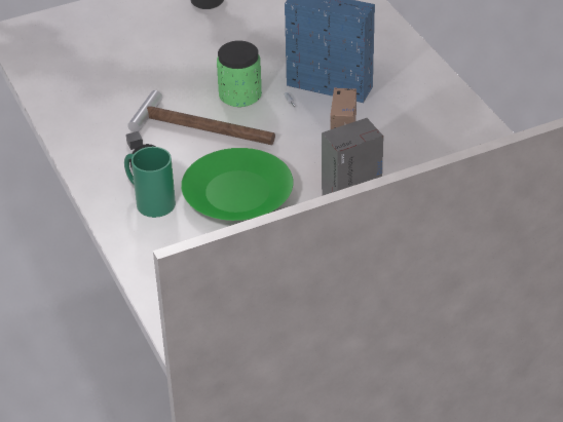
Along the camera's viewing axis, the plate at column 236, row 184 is 8.9 ft out.
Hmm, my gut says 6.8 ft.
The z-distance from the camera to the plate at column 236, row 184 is 8.9 ft.
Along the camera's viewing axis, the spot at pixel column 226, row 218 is 8.6 ft out.
